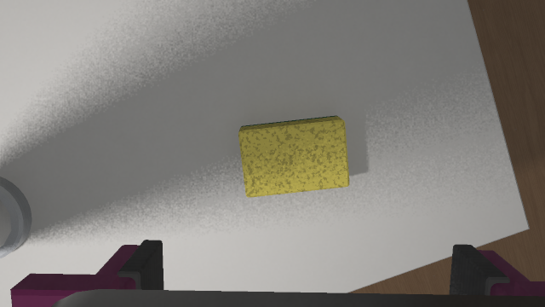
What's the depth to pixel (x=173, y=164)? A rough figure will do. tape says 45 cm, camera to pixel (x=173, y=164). 45 cm.
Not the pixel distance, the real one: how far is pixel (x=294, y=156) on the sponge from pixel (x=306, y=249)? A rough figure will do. 11 cm.
